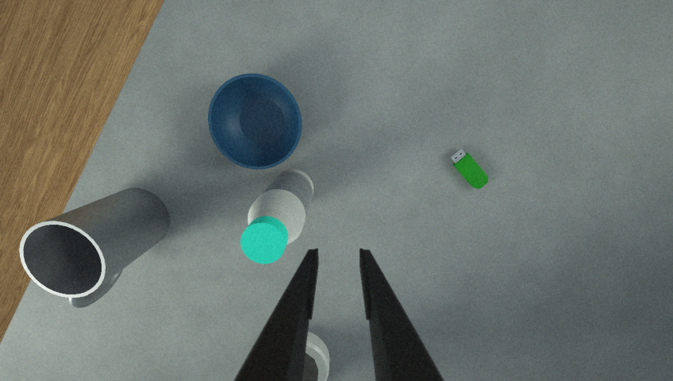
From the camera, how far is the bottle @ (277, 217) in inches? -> 8.9 inches
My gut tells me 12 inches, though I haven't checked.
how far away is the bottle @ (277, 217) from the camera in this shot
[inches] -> 8.9 inches
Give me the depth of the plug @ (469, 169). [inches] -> 13.1 inches
